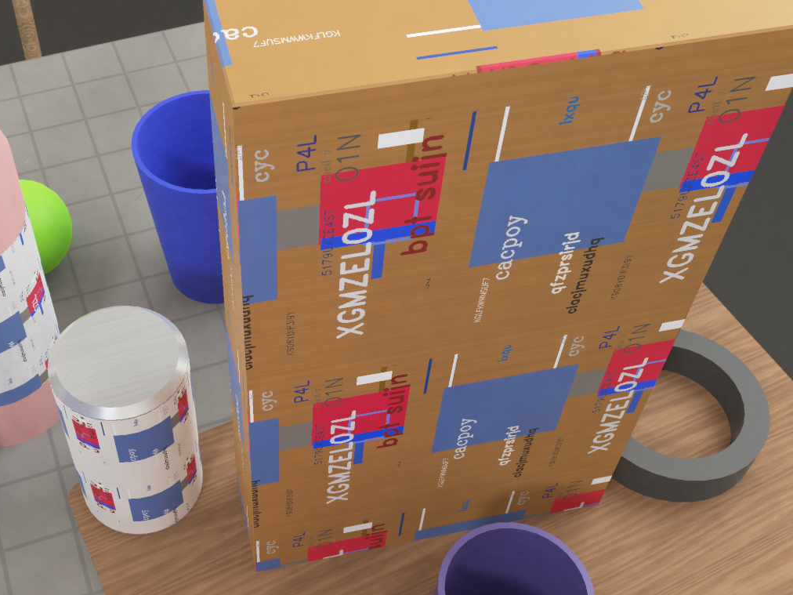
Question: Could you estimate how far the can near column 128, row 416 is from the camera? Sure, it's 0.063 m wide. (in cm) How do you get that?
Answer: Actual span ~ 6.3 cm, as given
Edges: (67, 438), (194, 400)
Span in the image = sqrt((194 - 67)**2 + (438 - 400)**2) = 133 px
Focal length ~ 1110 px
Distance = focal length * actual span / span in the image = 1110 * 6.3 / 133 = 52.6 cm
